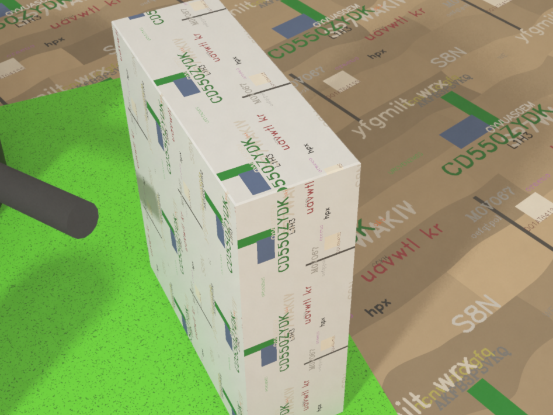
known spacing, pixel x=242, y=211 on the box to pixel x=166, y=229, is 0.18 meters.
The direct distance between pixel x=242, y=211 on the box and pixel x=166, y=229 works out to 0.18 meters.
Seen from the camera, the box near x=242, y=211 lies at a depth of 0.44 meters.
